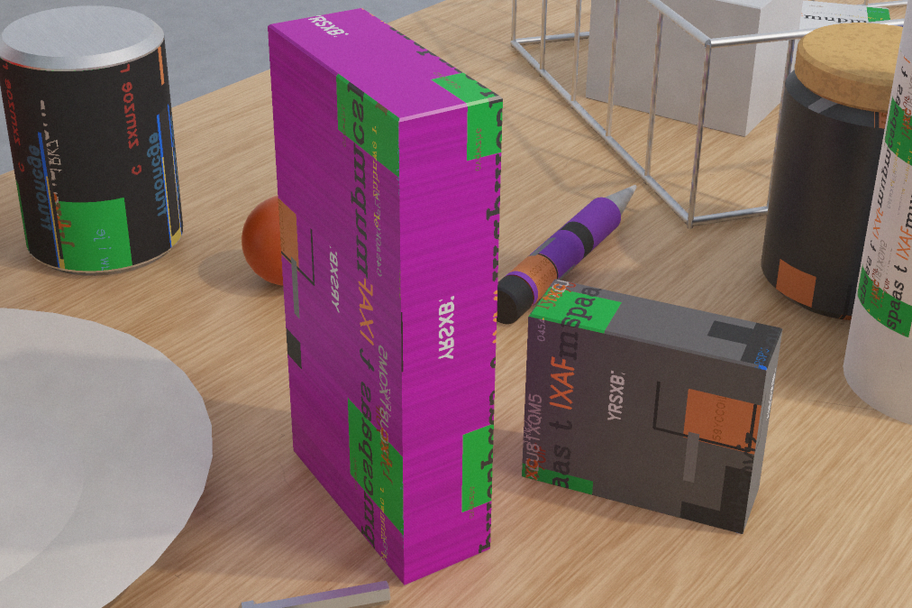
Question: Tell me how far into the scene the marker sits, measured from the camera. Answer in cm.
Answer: 65.1 cm

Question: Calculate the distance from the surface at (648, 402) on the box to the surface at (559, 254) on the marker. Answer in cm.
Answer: 16.8 cm

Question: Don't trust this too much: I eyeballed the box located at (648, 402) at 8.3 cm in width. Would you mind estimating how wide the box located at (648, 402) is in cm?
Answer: 8.9 cm

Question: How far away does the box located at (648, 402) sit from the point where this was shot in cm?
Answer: 49.4 cm

